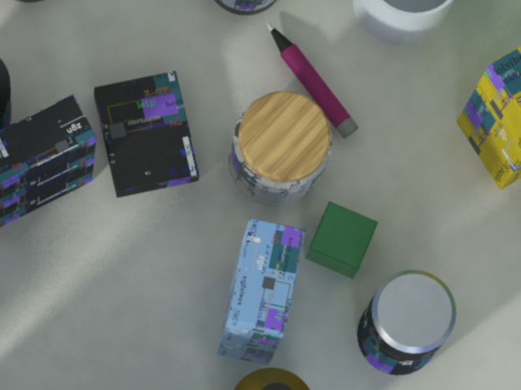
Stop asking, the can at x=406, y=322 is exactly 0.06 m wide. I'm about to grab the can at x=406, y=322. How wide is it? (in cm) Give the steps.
Real size: about 6.0 cm (given)
No estimate is needed, so the answer is 6.0 cm.
